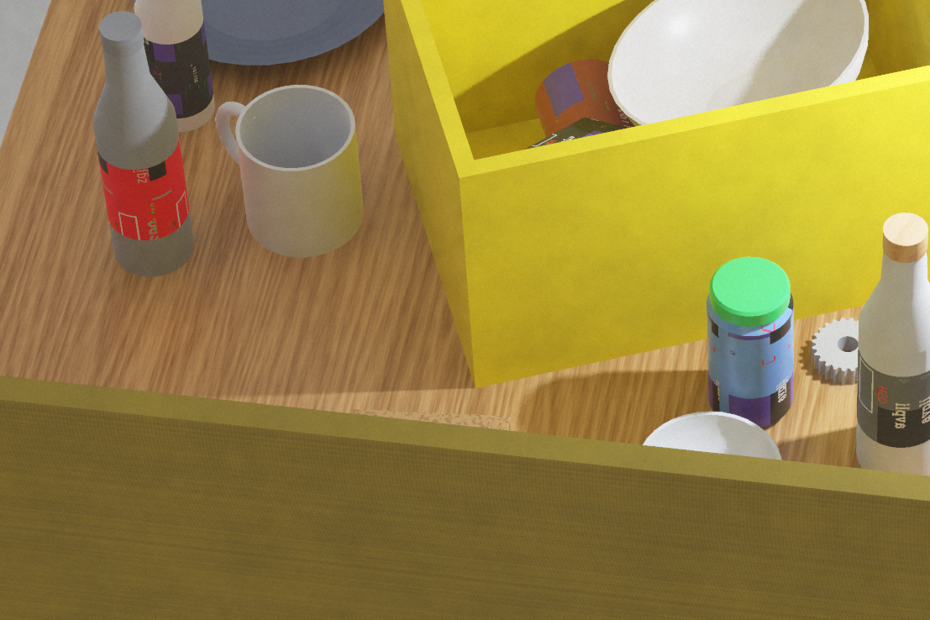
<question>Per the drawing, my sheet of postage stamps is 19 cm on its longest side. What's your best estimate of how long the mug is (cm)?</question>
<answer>13 cm or so.</answer>
